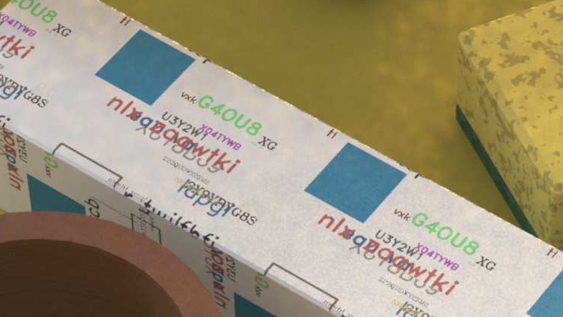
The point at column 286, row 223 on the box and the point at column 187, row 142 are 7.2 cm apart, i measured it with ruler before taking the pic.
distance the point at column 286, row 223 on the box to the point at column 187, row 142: 7.2 cm.
